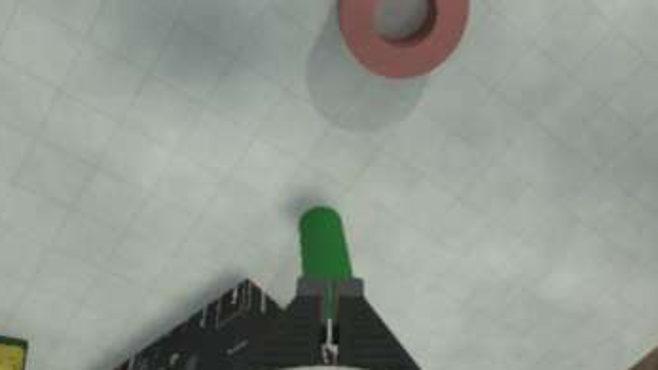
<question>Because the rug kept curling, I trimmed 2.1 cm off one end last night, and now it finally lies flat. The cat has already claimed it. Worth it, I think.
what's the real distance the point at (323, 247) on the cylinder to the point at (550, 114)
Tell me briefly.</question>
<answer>They're about 15.9 cm apart.</answer>
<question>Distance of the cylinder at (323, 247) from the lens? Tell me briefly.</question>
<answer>I'd say 27.9 cm.</answer>
